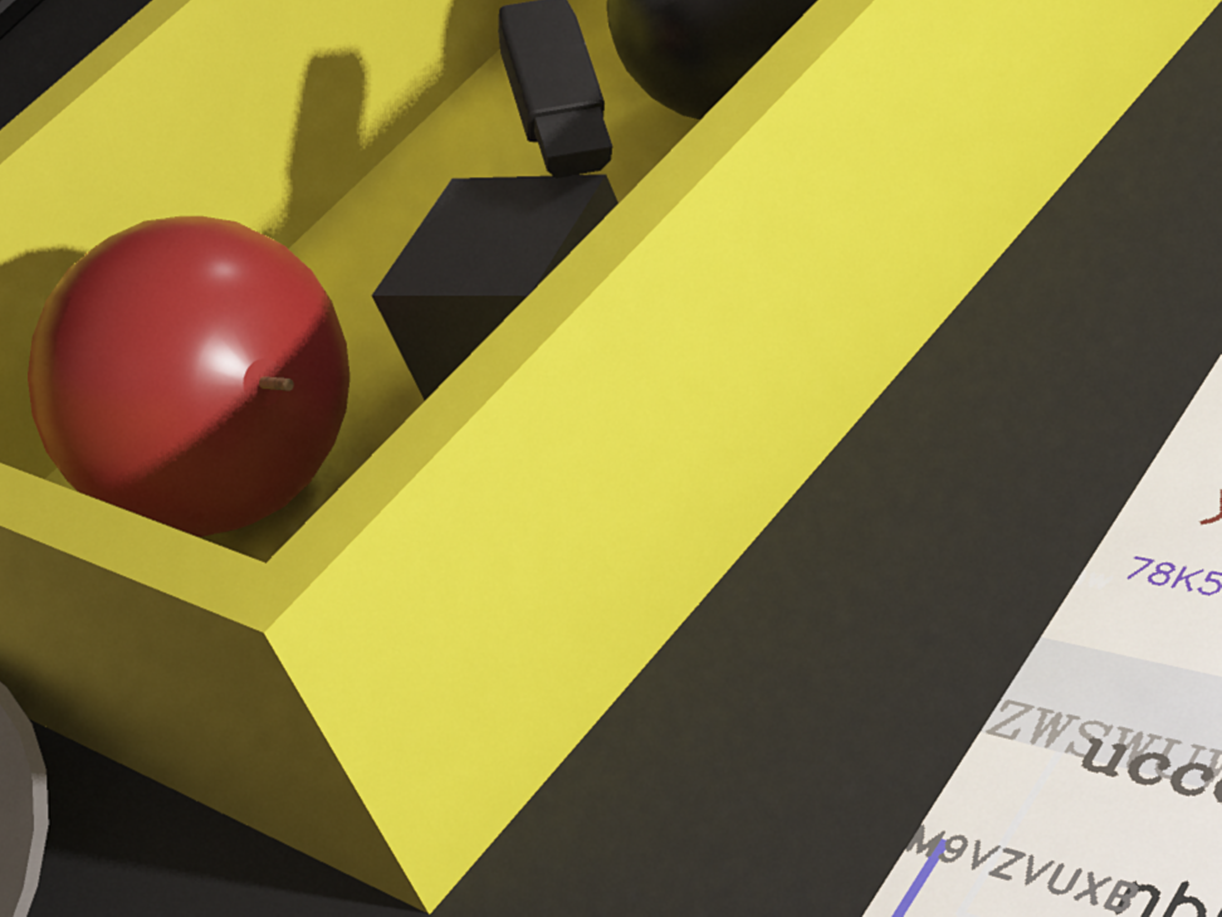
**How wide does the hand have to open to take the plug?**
About 19 millimetres.

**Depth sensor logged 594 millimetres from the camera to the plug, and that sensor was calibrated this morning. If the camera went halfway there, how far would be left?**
297 millimetres.

